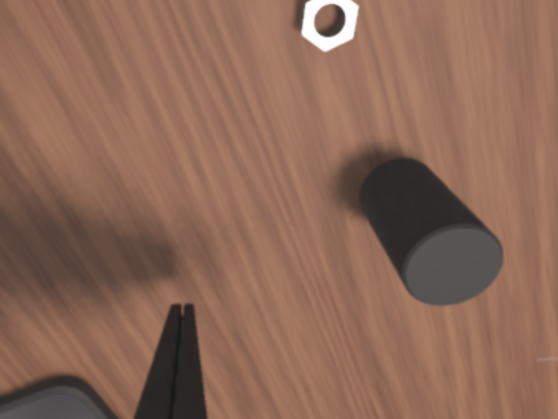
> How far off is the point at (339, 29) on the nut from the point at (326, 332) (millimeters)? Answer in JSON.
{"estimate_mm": 108}
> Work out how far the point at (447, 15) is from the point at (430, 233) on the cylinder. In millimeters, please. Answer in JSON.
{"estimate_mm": 60}
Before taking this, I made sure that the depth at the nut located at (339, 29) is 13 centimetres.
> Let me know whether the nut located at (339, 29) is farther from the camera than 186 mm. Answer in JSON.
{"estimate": false}
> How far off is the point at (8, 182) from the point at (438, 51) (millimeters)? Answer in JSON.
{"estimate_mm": 135}
